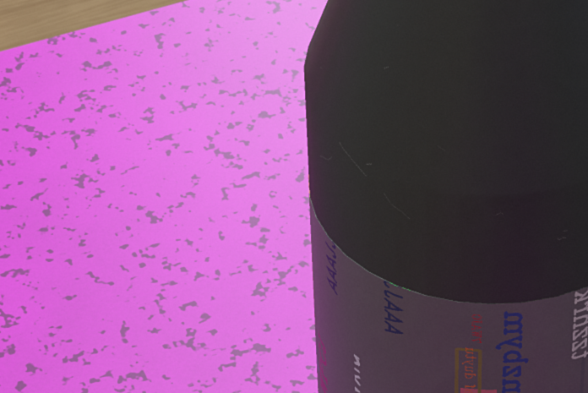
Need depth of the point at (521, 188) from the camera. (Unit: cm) The depth is 37.5cm.
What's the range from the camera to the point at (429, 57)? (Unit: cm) It's about 37cm away.
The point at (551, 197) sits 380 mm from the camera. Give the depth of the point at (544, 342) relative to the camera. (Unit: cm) It's 40.1cm away.
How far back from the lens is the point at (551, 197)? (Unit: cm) Using the given value, 38cm.
